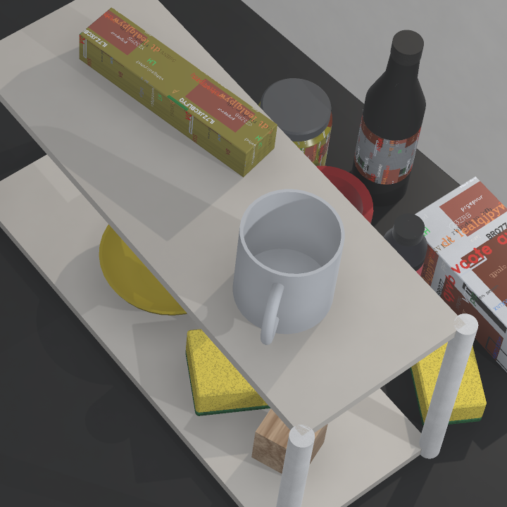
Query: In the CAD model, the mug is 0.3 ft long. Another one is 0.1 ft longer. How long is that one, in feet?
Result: 0.4 ft.
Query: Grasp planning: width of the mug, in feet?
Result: 0.2 ft.
